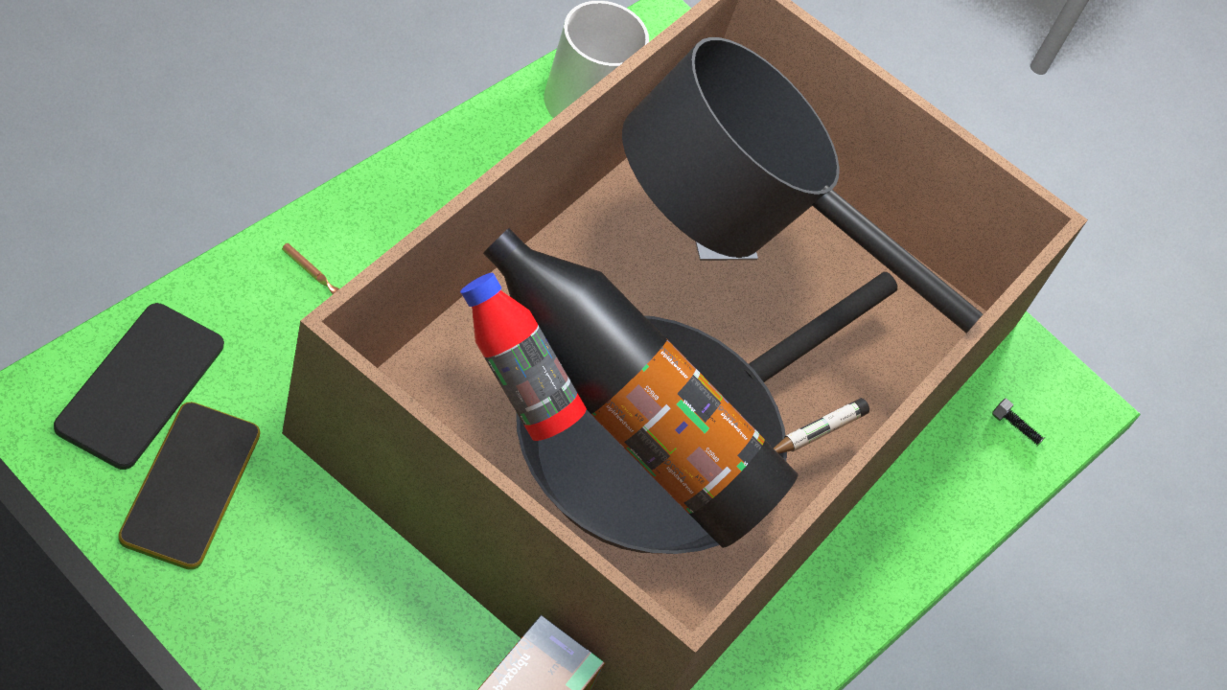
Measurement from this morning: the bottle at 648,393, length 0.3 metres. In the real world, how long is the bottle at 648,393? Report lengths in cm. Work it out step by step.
Real span = 30.0 cm (your figure)
There's nothing to calculate: the length is 30.0 cm.
